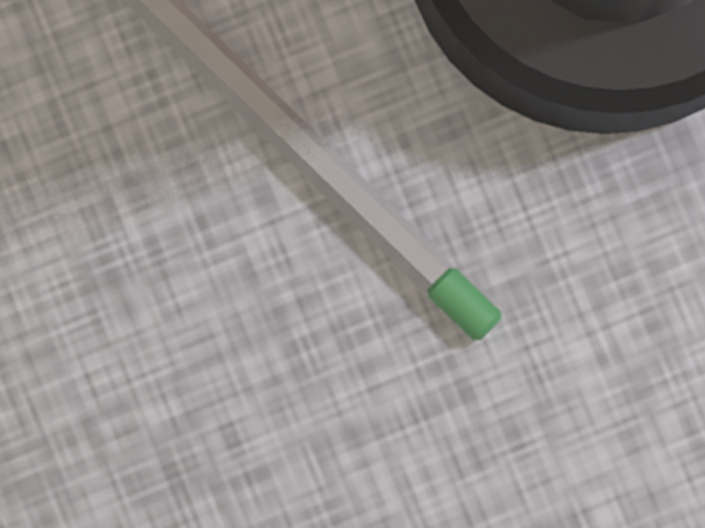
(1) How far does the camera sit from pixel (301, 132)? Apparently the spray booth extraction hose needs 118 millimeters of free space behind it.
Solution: Measured from the camera, pixel (301, 132) is 752 millimeters away.
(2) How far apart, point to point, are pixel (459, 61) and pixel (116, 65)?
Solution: The straight-line distance between pixel (459, 61) and pixel (116, 65) is 70 millimeters.
